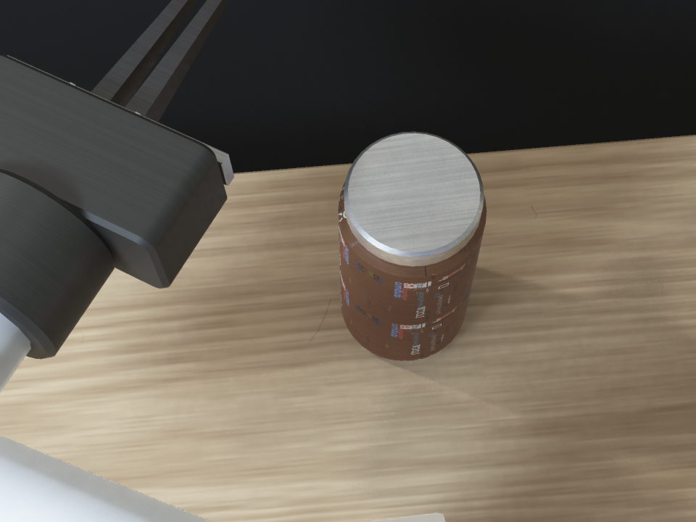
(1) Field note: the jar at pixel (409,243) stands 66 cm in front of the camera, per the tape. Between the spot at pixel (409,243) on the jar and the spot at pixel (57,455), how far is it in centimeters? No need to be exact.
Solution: 27 cm
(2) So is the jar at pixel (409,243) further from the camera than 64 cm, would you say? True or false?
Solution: true
